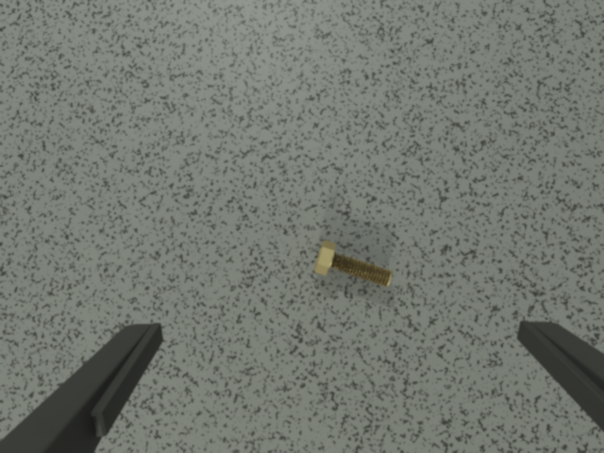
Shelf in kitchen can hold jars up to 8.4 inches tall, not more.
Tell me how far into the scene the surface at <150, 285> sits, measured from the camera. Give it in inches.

7.9 inches

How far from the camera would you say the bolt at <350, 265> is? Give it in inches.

7.4 inches

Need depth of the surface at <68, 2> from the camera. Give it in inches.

8.8 inches

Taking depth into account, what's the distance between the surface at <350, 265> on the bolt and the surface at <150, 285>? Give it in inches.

4.4 inches

